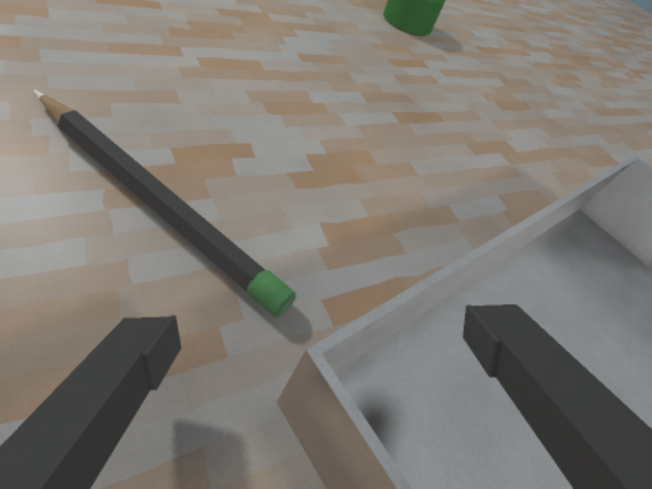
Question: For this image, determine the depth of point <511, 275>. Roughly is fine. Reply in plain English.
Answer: The distance between the lens and point <511, 275> is 16 cm.

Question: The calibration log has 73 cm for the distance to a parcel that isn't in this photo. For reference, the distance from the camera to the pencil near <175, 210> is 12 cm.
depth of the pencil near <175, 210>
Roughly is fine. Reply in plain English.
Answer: The range from the camera to the pencil near <175, 210> is 12 cm.

